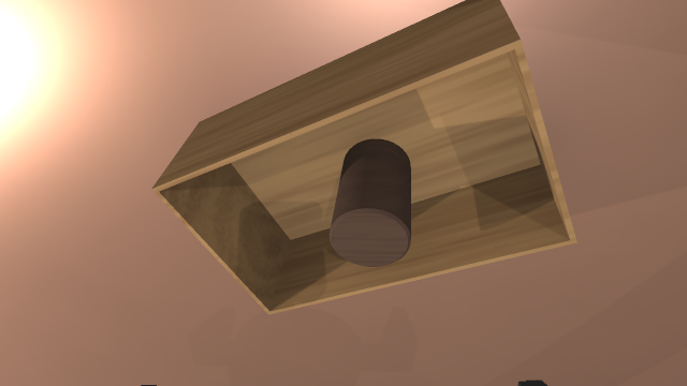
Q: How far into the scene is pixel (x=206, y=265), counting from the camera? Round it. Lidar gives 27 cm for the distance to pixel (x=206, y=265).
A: 27 cm
